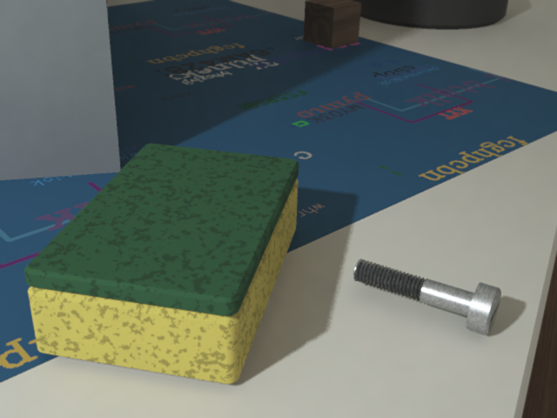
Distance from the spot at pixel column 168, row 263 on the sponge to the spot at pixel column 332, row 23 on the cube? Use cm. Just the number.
34.7
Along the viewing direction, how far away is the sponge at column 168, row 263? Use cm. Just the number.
19.4
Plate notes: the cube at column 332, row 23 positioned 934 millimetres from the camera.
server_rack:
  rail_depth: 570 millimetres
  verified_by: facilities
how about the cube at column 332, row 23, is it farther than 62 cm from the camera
yes
